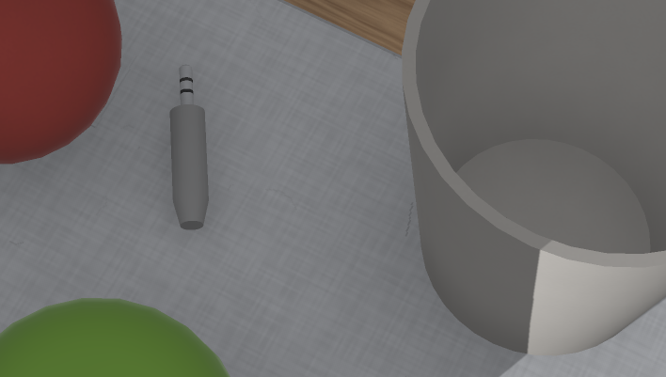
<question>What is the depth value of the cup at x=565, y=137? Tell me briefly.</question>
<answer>45.9 cm or so.</answer>
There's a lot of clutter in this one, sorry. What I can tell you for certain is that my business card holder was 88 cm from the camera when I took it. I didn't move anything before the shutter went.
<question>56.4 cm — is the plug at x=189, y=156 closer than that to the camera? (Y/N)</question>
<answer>Y</answer>
